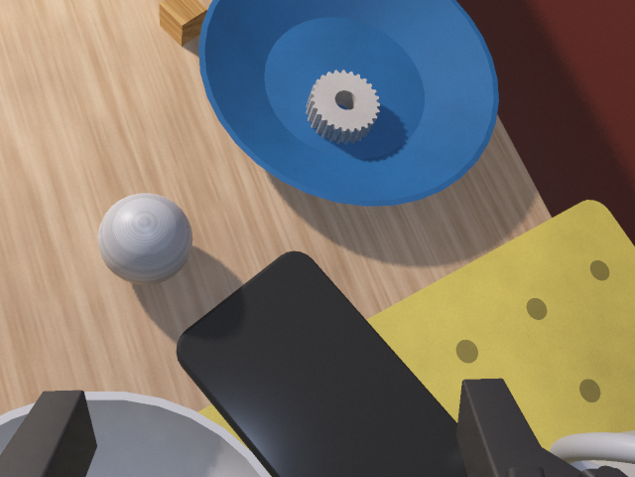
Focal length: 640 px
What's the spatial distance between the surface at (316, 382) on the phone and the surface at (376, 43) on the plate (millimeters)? Looks like 195 millimetres.
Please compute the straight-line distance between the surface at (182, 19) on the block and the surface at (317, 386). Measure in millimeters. ~194 millimetres
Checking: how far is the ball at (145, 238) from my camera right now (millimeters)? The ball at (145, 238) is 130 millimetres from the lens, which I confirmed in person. The camera is 130 millimetres from the ball at (145, 238).
